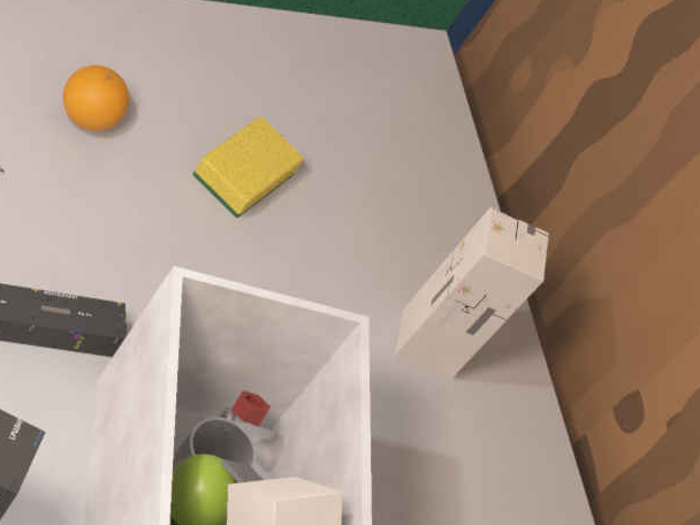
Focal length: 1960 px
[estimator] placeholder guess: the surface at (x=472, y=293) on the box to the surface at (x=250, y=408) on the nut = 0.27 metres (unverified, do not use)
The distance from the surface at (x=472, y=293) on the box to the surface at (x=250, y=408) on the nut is 0.29 metres.
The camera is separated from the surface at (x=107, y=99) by 2.11 metres.
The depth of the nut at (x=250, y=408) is 1.92 metres.
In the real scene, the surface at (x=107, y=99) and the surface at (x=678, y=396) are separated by 0.69 metres, point to point.
